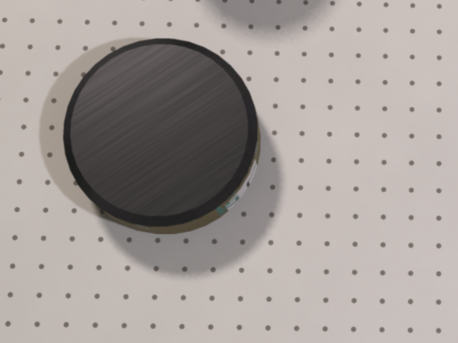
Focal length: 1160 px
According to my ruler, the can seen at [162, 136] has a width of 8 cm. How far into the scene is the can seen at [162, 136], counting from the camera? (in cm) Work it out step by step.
Actual size: about 8.0 cm (from the question)
Endpoints: (69, 167), (254, 106)
Size in the image = sqrt((254 - 69)^2 + (167 - 106)^2) = 195 px
Depth = focal length * actual size / size in the image = 1160 * 8.0 / 195 = 47.6 cm
